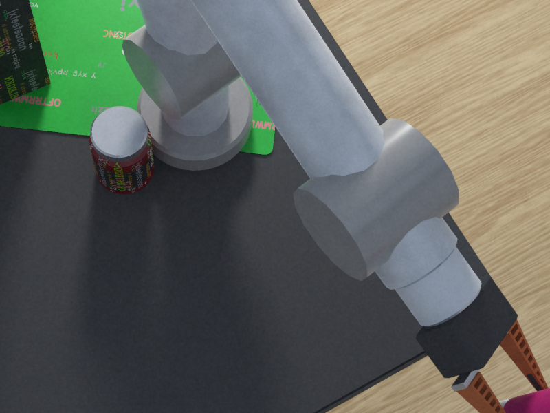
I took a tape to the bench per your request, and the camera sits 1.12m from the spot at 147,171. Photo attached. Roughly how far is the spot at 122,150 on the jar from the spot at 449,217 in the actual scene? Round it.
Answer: 0.3m
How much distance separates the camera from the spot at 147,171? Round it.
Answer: 1.12m
